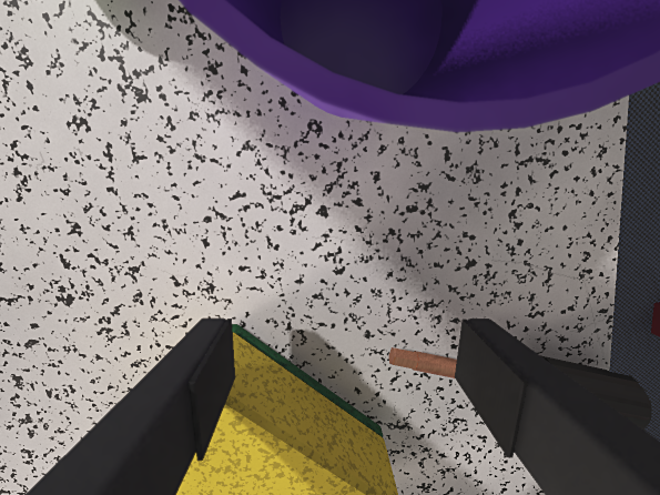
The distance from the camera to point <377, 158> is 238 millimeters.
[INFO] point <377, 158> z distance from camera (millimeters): 238
